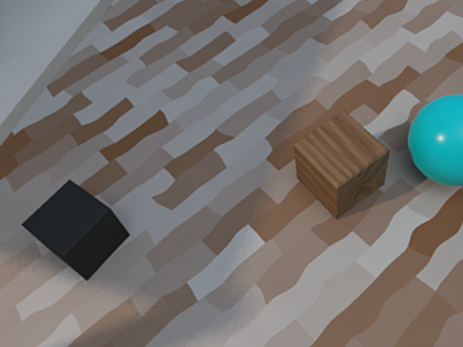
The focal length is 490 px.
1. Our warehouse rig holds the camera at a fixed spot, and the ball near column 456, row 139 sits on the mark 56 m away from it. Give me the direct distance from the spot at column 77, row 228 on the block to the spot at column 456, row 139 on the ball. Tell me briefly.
roughly 0.181 m
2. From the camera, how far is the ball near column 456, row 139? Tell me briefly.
56 m can't be right. It looks like about 0.229 m.
